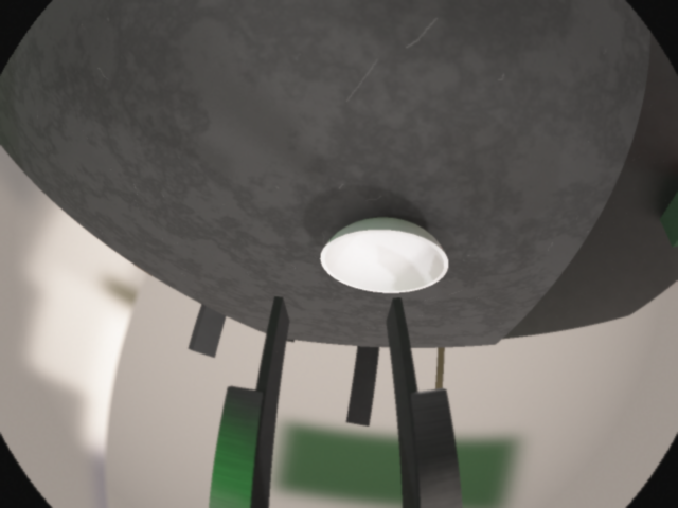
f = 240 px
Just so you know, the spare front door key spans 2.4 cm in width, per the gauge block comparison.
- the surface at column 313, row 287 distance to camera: 30 cm
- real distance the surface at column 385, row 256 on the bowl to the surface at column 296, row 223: 7.9 cm
